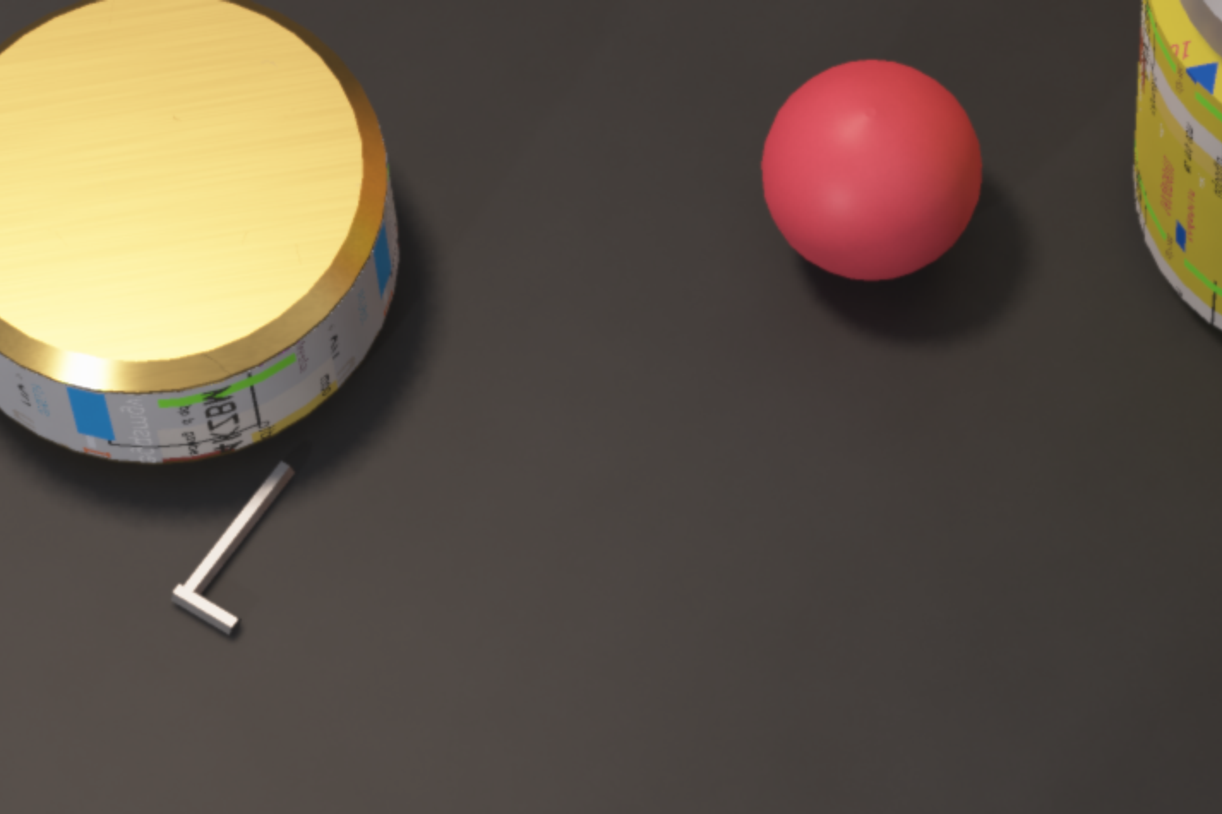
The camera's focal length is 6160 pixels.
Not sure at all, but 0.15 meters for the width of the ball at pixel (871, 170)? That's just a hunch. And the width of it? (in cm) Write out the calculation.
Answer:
Depth ~ 110.8 cm
Edges: (773, 218), (968, 121)
Apparent span = sqrt((968 - 773)**2 + (218 - 121)**2) = 218 px
Real span = depth * apparent span / focal length = 110.8 * 218 / 6160 = 3.9 cm
